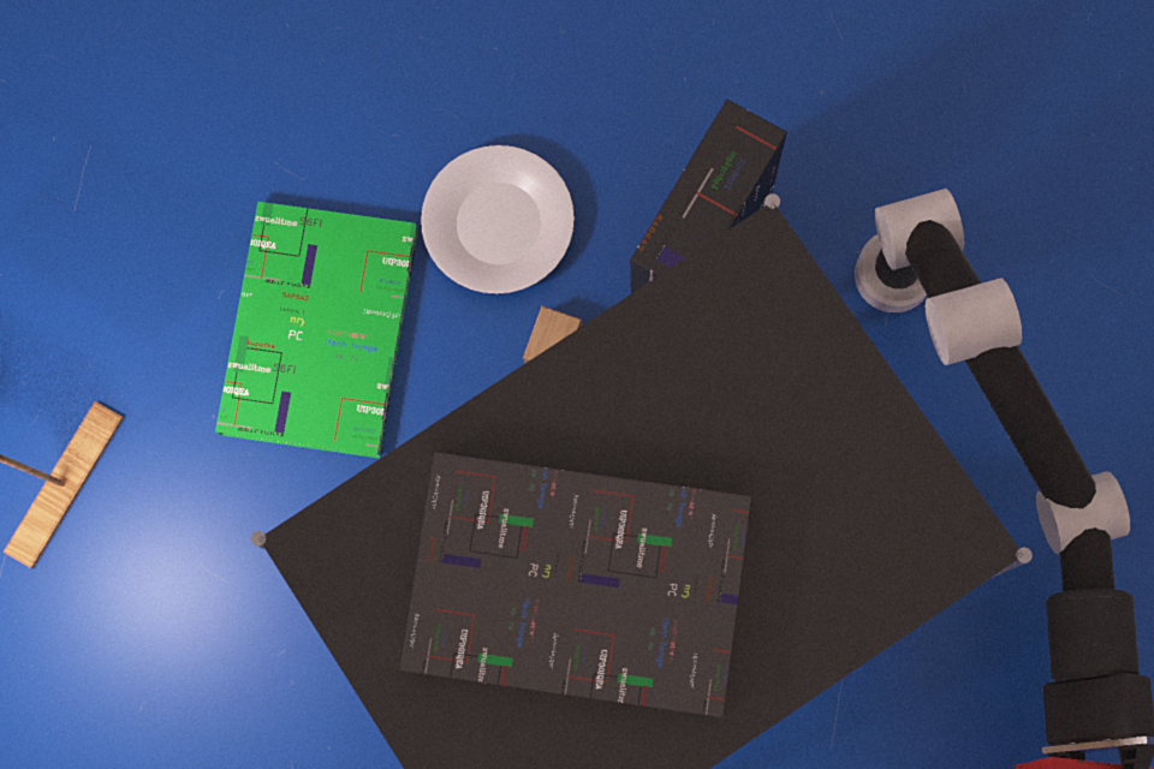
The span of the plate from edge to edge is 14.1 centimetres.
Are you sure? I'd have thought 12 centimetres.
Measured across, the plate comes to 14.1 centimetres.
